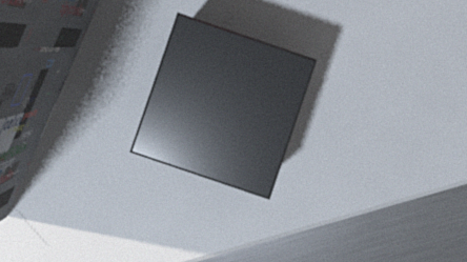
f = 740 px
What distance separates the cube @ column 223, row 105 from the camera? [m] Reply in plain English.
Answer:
The distance between the lens and the cube @ column 223, row 105 is 0.225 m.
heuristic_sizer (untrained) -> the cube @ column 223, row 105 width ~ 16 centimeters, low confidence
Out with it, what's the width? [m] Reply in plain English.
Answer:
The cube @ column 223, row 105 measures 0.044 m across.
